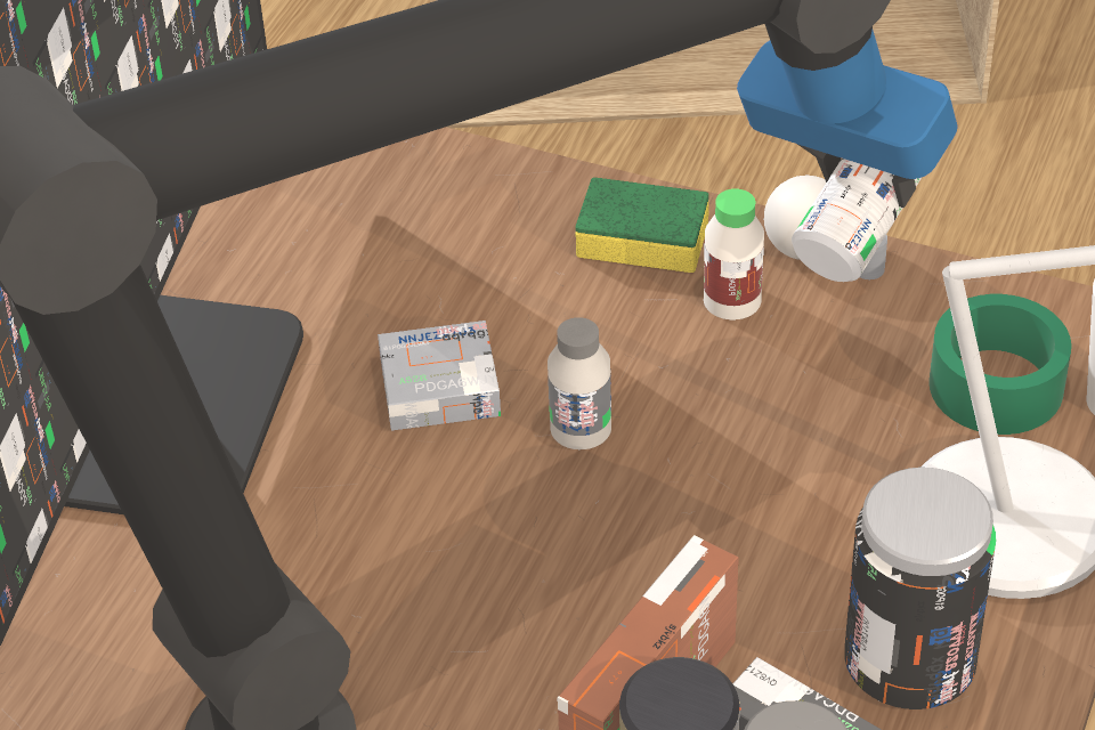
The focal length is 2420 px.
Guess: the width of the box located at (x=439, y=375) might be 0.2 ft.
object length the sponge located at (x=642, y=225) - 0.3 ft
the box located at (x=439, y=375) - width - 0.3 ft
